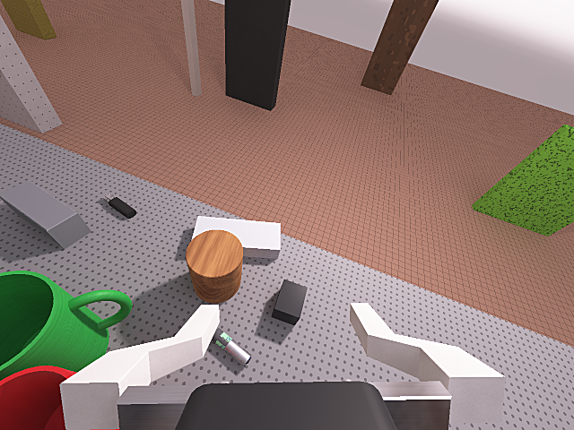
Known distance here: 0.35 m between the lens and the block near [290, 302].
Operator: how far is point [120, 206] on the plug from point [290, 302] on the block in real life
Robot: I get 0.344 m.
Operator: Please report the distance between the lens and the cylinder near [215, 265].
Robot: It's 0.308 m away.
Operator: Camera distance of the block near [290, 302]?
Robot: That's 0.35 m.
